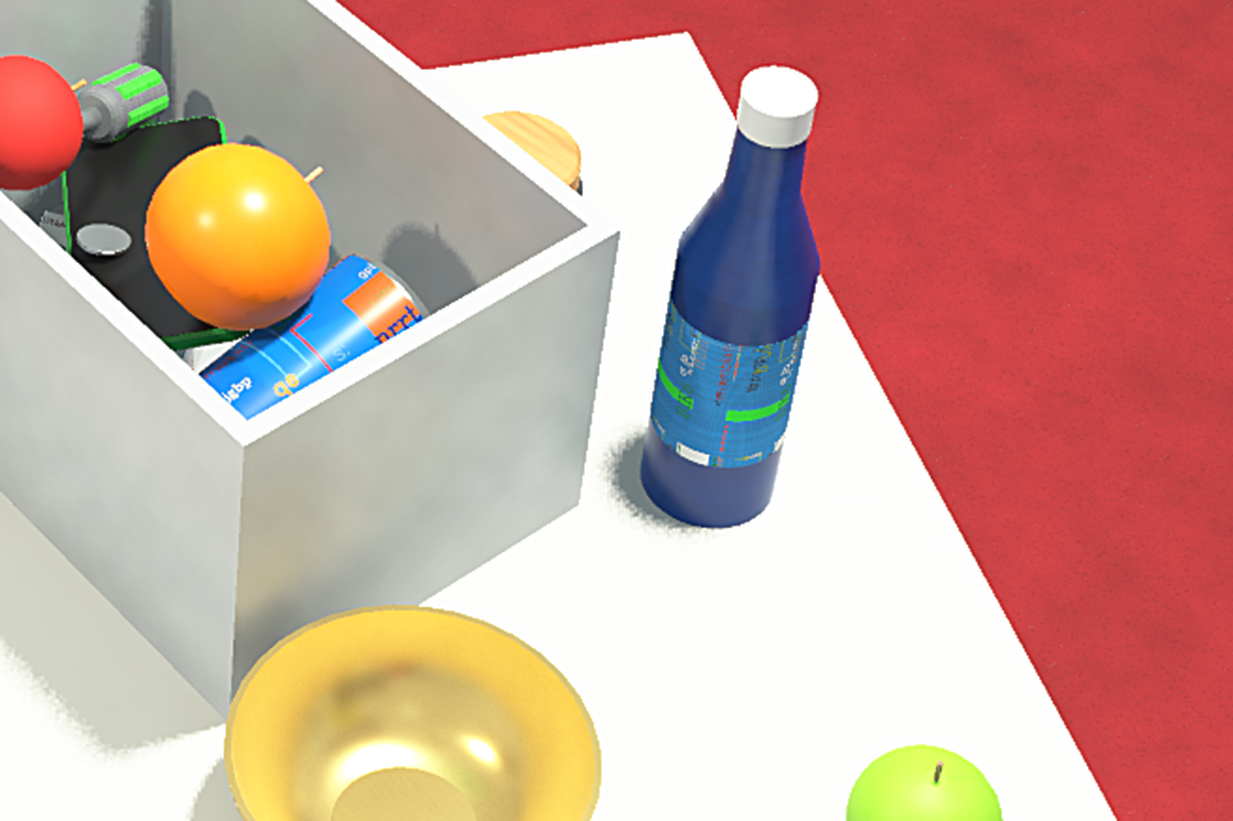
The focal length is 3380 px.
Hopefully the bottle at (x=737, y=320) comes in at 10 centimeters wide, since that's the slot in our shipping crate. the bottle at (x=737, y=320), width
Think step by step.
Distance from the camera ≈ 141.5 cm
Edge pixels: (672, 285), (811, 309)
Span in the image = √((811 − 672)² + (309 − 285)²) = 141 px
Physical span = distance from the camera × span in the image / focal length = 141.5 × 141 / 3380 = 5.9 cm
